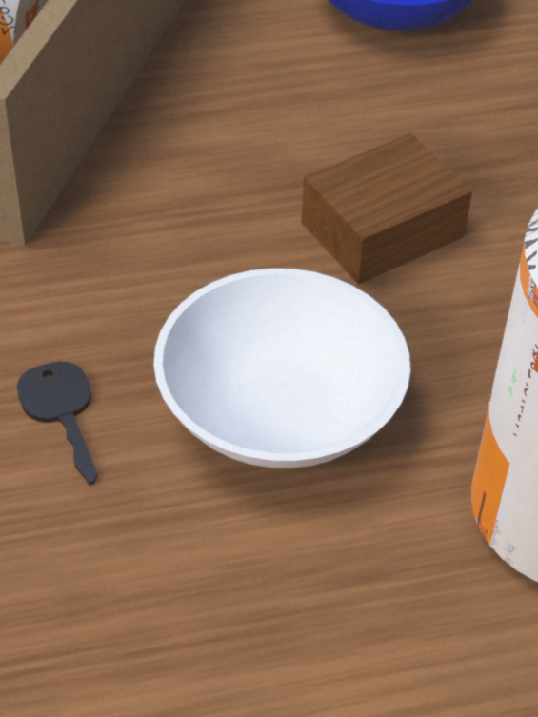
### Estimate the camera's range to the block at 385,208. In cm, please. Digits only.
58.8

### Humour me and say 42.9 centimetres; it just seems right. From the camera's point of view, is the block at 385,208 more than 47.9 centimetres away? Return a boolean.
true

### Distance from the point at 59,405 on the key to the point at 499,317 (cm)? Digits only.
17.6

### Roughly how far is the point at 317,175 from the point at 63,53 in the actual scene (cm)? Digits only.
11.2

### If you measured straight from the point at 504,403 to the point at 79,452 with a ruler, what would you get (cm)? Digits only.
15.8

